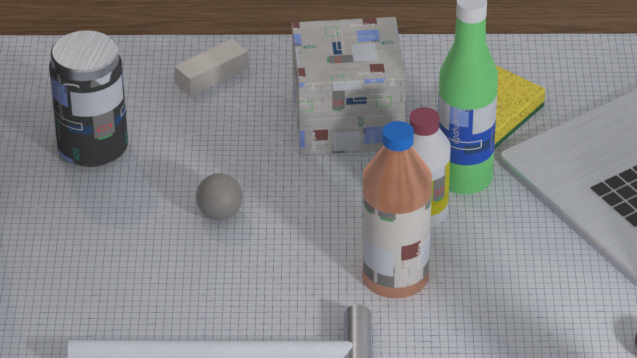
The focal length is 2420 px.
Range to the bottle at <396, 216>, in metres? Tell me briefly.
The depth of the bottle at <396, 216> is 2.35 m.
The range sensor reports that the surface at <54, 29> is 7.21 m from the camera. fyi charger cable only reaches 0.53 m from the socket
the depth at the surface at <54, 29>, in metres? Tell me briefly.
The depth of the surface at <54, 29> is 7.21 m.
